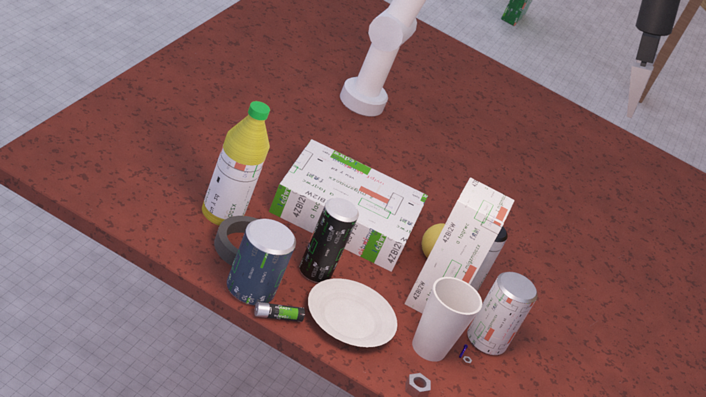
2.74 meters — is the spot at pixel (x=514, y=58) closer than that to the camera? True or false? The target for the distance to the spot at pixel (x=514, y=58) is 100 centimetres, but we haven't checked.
false

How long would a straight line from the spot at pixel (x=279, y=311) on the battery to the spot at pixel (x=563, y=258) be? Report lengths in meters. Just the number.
0.62

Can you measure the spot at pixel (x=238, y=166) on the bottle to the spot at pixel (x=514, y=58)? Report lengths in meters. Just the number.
2.57

